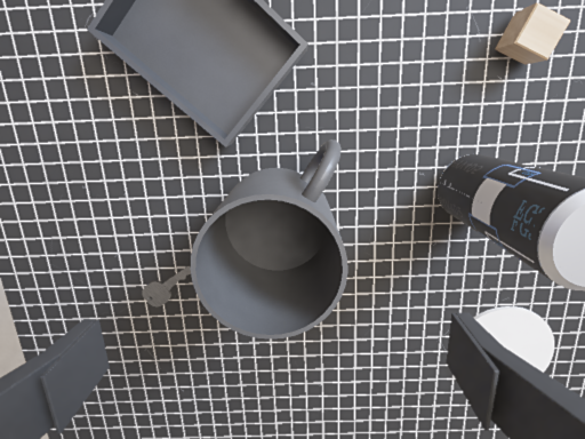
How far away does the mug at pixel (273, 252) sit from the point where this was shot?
307 mm
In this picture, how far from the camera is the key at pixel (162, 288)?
318 mm
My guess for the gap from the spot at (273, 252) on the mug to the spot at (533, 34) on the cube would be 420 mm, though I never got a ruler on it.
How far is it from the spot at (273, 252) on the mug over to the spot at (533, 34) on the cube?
242 mm
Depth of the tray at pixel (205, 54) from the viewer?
264 mm
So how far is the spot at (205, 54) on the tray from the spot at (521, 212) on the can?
231 mm
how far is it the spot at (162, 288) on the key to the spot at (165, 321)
36 mm
